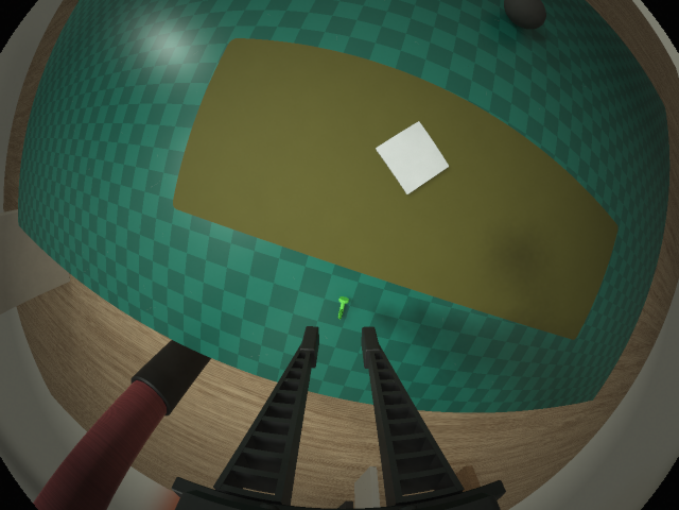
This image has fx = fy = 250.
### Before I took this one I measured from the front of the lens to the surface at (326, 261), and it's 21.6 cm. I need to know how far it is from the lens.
21.6 cm

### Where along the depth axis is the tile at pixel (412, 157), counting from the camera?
approximately 19 cm

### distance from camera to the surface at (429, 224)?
approximately 20.5 cm

